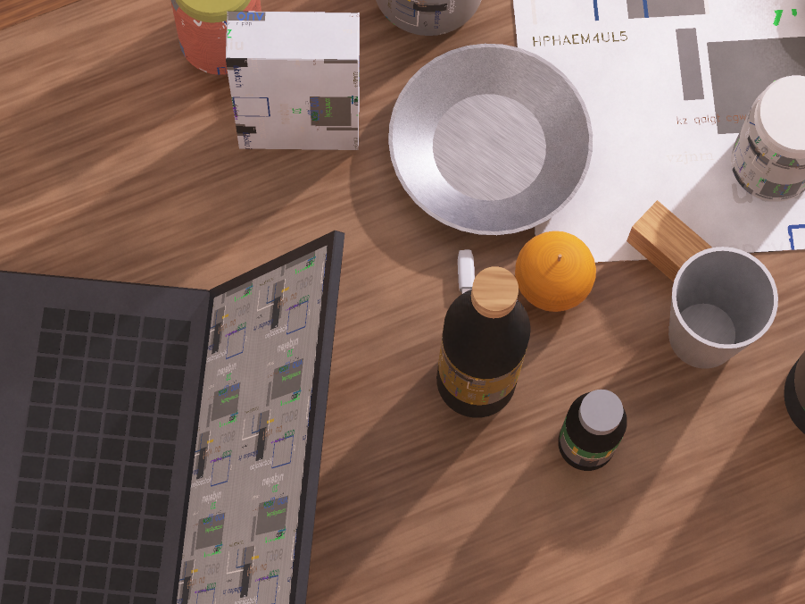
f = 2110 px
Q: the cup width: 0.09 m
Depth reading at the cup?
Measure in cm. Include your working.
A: Actual size ≈ 9.0 cm (from the question)
Edges: (669, 337), (766, 268)
Size in the image = √((766 − 669)² + (337 − 268)²) = 119 px
Depth = focal length × actual size / size in the image = 2110 × 9.0 / 119 = 159.6 cm
